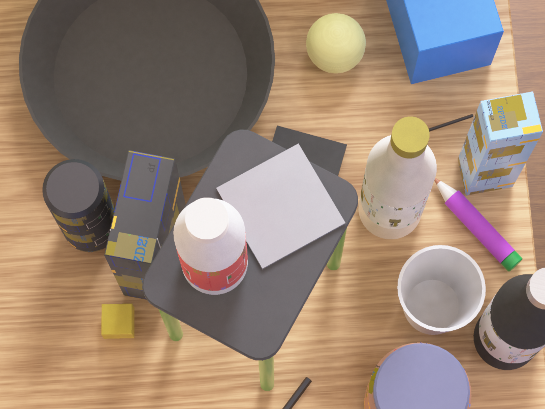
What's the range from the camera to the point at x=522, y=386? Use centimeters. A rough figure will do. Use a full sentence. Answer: The point at x=522, y=386 has a depth from the camera of 139 cm.
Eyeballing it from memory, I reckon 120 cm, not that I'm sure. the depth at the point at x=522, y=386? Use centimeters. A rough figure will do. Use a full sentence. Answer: Along the camera's viewing axis, the point at x=522, y=386 is 139 cm out.
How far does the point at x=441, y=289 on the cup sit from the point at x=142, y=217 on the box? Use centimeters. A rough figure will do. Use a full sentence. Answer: Taking depth into account, the point at x=142, y=217 on the box and the point at x=441, y=289 on the cup are 31 cm apart.
